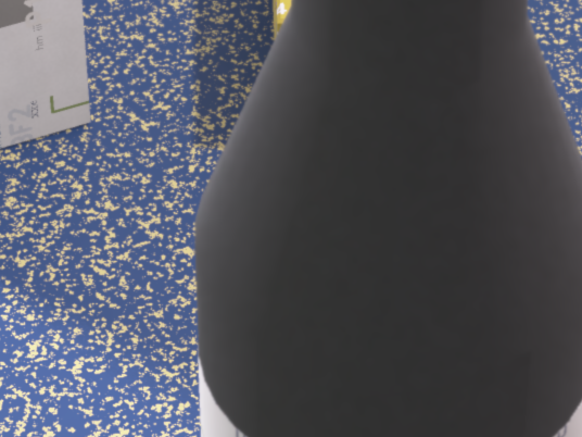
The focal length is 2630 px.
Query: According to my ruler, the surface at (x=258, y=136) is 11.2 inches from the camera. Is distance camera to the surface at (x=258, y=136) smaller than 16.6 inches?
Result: yes
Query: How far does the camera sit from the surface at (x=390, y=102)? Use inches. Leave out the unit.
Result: 10.7
